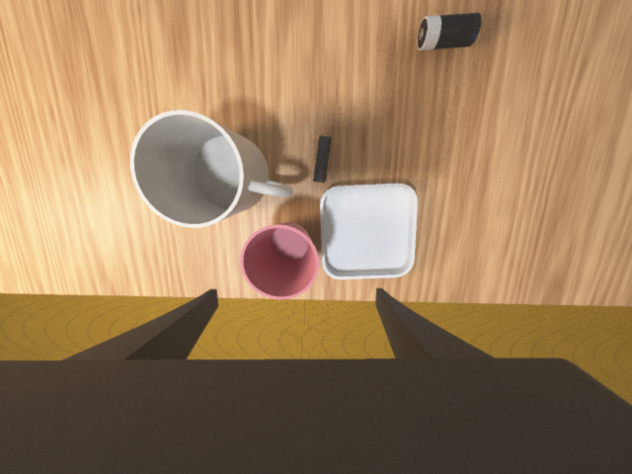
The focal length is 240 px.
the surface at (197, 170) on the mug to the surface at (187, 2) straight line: 7 in
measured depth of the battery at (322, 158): 11 in
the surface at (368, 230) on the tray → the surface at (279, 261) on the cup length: 5 in
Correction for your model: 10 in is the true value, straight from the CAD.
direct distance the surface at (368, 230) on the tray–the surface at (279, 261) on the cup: 10 in
